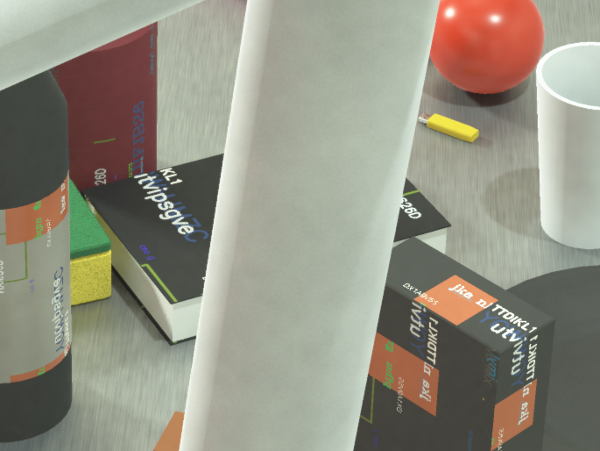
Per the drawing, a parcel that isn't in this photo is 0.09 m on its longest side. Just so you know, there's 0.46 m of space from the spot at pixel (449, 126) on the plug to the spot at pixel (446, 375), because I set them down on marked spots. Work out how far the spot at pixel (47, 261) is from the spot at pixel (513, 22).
0.44 m
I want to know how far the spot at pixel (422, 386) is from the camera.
1.39 m
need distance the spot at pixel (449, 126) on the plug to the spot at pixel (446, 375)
0.46 m
